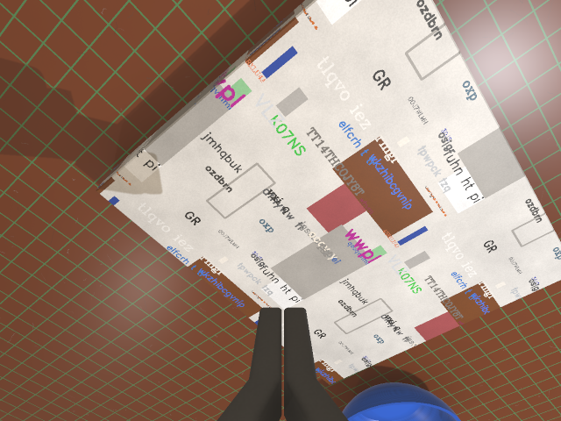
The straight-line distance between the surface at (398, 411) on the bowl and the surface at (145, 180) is 13.3 in.
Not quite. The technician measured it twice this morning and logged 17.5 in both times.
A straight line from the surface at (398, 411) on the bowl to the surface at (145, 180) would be 17.5 in long.
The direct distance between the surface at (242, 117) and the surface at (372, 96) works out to 3.5 in.
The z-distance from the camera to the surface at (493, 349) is 18.2 in.
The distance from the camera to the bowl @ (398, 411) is 20.6 in.
